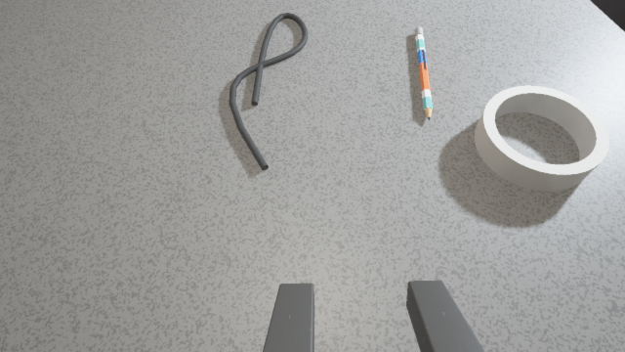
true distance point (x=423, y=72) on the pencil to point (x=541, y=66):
0.12 metres
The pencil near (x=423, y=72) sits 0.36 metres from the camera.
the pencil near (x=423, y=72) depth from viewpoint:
0.36 metres
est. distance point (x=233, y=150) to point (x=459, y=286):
0.21 metres
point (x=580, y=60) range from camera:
0.37 metres
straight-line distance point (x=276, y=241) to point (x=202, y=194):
0.08 metres
